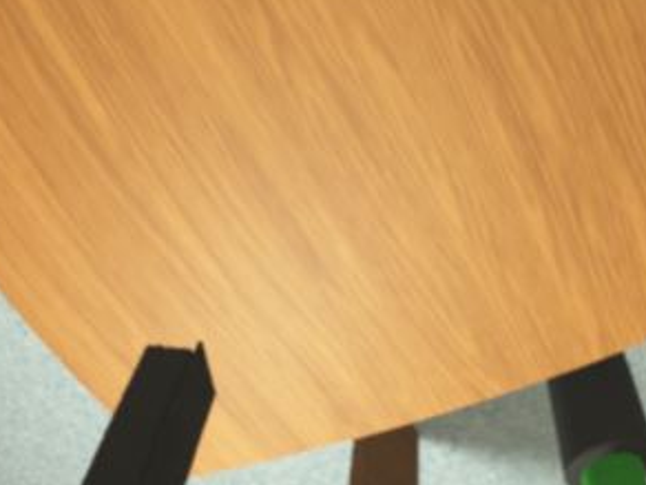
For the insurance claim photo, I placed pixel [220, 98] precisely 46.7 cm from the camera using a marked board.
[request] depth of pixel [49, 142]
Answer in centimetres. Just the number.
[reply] 51.2
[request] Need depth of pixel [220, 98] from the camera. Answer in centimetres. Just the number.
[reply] 46.7
